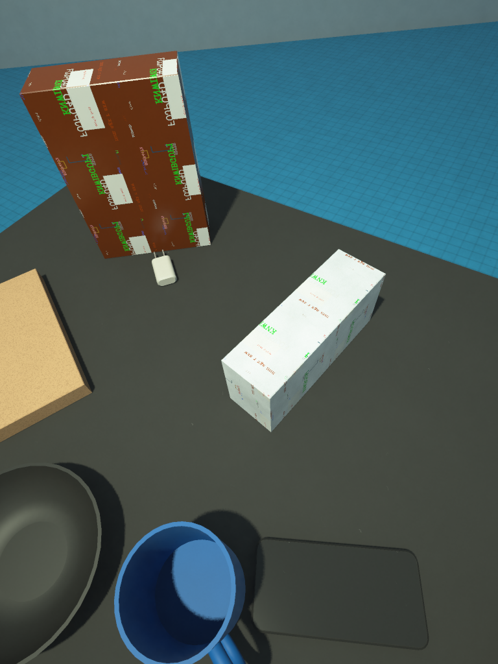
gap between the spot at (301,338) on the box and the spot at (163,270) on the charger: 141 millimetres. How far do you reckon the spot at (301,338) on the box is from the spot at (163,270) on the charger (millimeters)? 141mm
